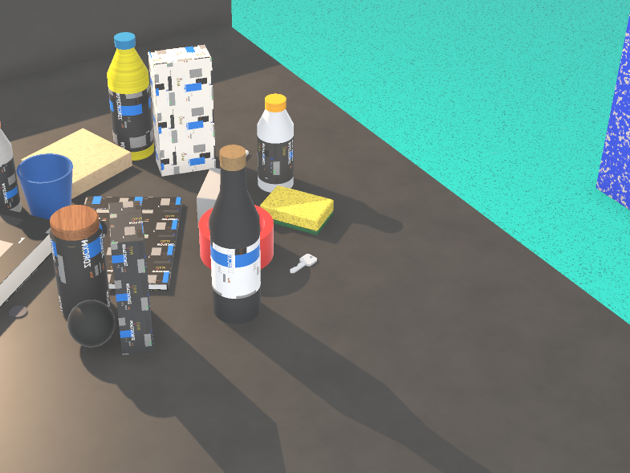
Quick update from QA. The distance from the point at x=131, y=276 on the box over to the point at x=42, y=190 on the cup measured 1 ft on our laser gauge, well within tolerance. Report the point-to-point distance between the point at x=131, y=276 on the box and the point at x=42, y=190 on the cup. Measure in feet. 1 ft
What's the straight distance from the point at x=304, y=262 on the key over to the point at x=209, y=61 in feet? approx. 1 ft
